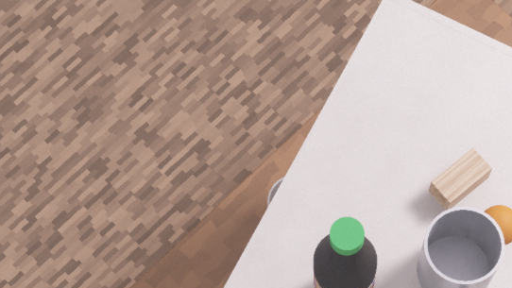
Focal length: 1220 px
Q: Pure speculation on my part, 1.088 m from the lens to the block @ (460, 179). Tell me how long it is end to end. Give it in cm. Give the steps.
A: Depth ~ 127.4 cm
Endpoints: (436, 198), (484, 159)
Size in pixels = sqrt((484 - 436)**2 + (198 - 159)**2) = 62 px
Actual size = depth * size in pixels / focal length = 127.4 * 62 / 1220 = 6.5 cm
